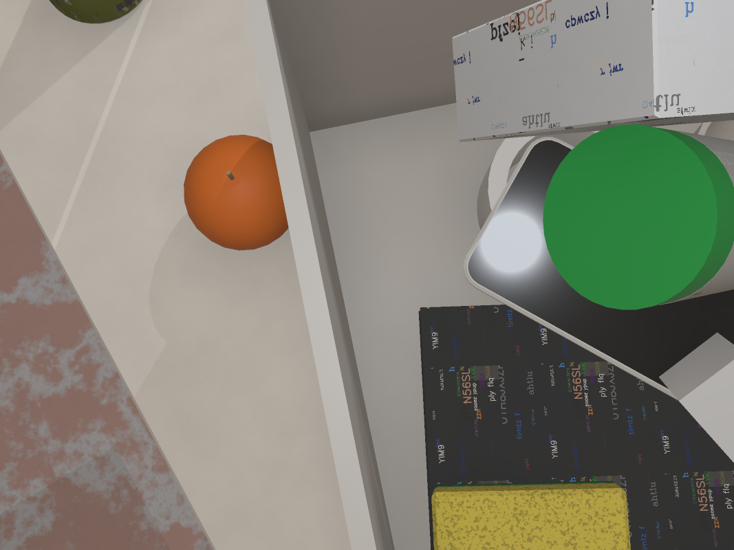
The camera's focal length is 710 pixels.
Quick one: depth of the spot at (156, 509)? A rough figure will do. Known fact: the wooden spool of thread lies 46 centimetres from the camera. 132 centimetres.
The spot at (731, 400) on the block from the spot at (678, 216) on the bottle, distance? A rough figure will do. 11 centimetres.
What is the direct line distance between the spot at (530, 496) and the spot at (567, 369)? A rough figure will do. 9 centimetres.
